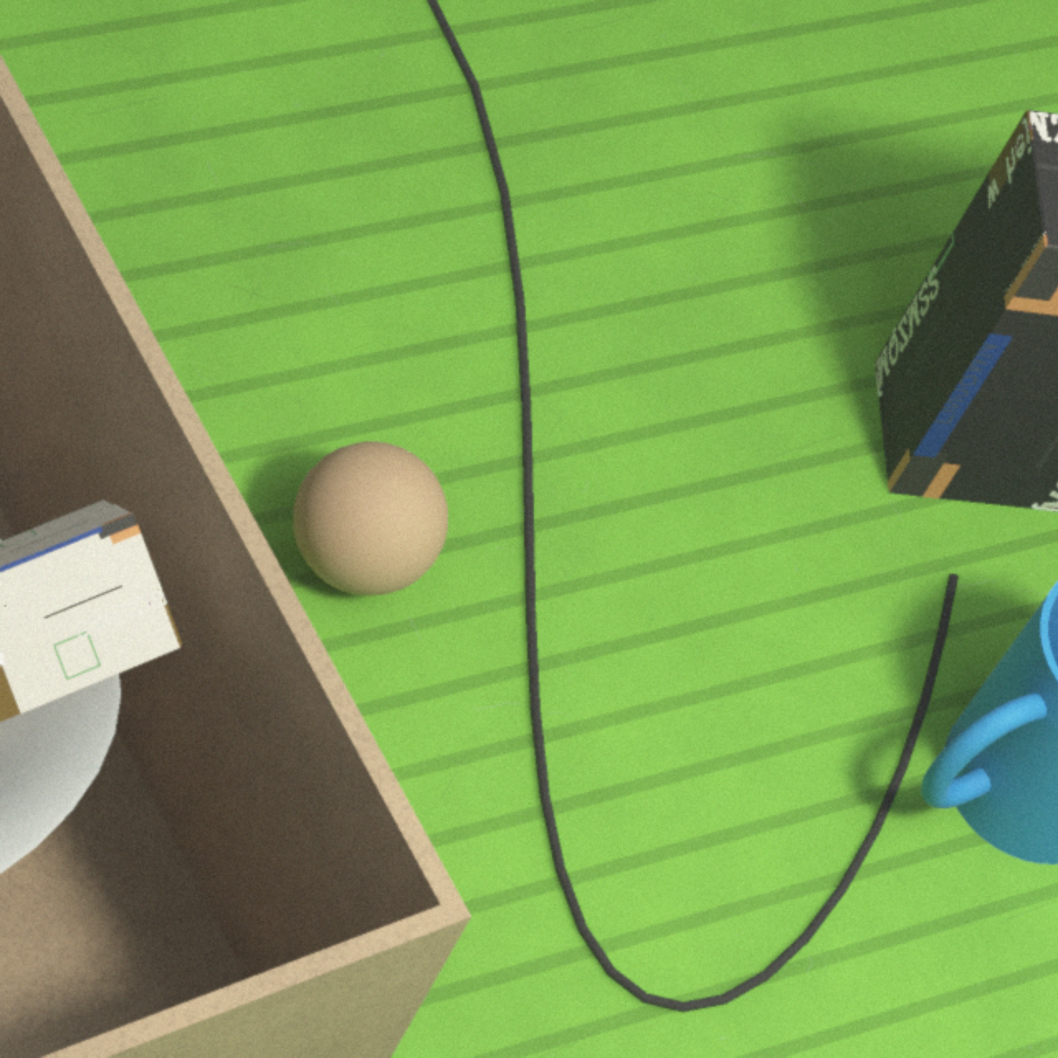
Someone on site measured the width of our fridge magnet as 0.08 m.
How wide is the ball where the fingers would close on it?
Around 0.06 m, I'd say.
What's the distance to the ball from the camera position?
Somewhere near 1.51 m.
